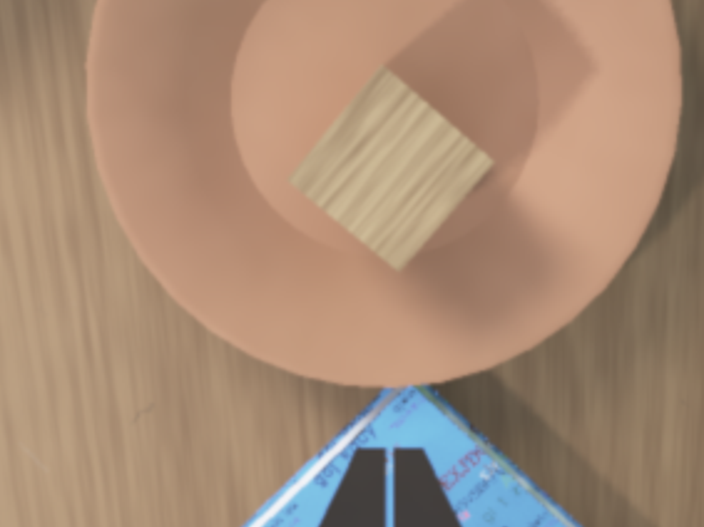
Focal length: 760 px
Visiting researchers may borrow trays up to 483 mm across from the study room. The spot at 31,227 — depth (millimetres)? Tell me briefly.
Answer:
I'd estimate 239 mm.
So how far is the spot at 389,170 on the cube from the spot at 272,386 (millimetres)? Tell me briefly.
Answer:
My estimate is 93 mm.
